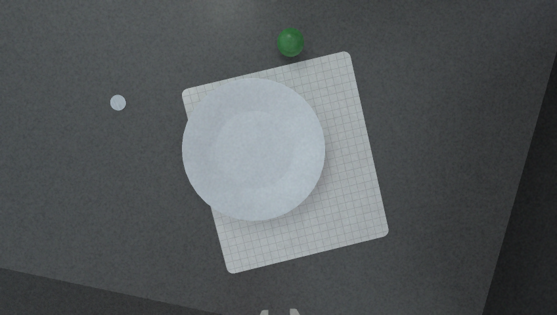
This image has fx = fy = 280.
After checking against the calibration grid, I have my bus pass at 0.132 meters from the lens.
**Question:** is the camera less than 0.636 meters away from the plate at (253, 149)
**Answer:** yes

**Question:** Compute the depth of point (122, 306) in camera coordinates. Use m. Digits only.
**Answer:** 1.08

